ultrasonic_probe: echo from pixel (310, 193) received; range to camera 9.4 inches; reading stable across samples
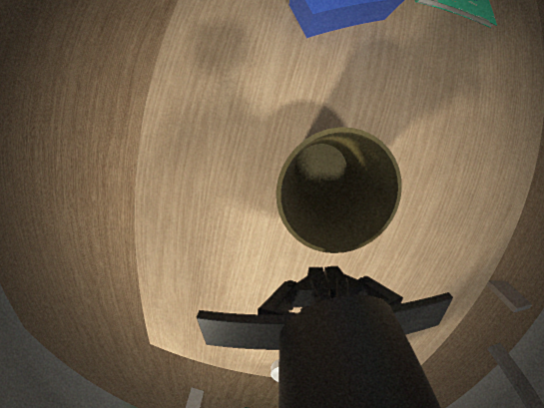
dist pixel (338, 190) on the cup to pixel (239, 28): 8.3 inches
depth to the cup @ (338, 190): 9.2 inches
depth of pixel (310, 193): 9.4 inches
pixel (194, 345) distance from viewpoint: 13.8 inches
